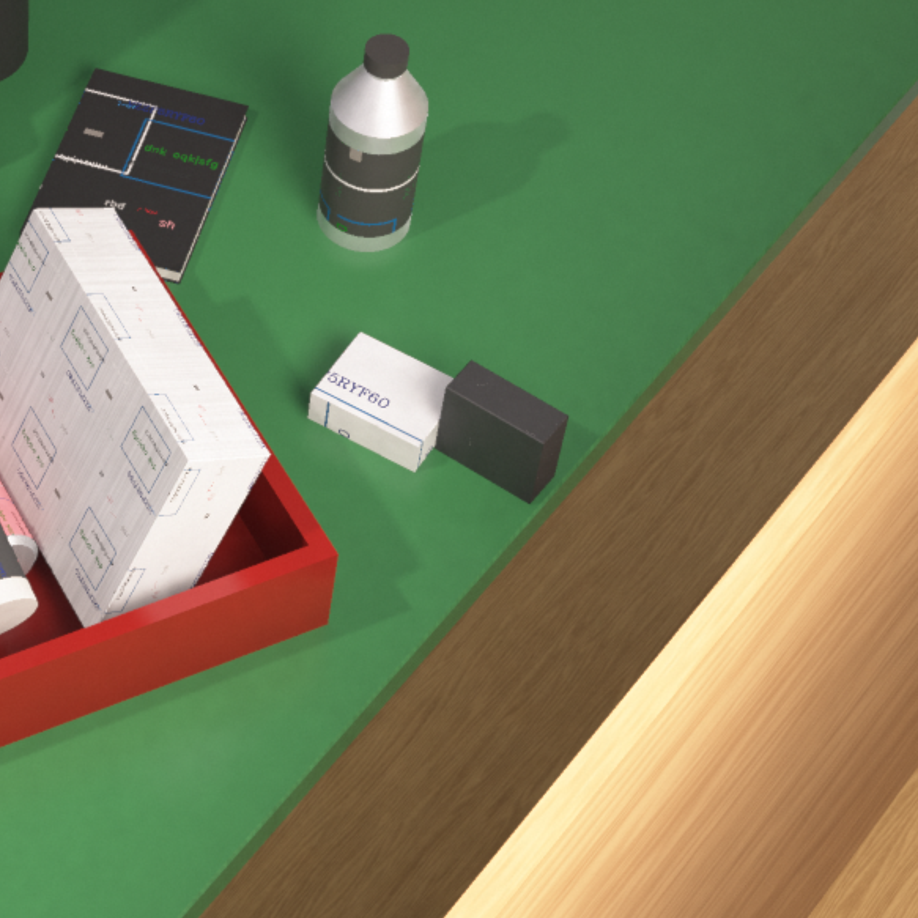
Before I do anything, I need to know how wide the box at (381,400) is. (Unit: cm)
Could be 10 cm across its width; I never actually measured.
Roughly 8 cm.
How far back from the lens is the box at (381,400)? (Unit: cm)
Estimated at 200 cm.
